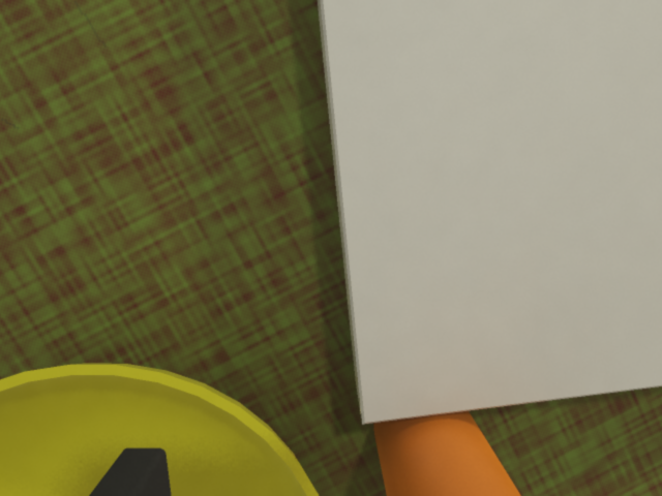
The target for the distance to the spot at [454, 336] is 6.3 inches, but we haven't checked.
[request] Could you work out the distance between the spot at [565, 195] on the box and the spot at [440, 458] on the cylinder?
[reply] 3.2 inches
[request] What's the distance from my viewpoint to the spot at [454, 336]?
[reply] 5.9 inches
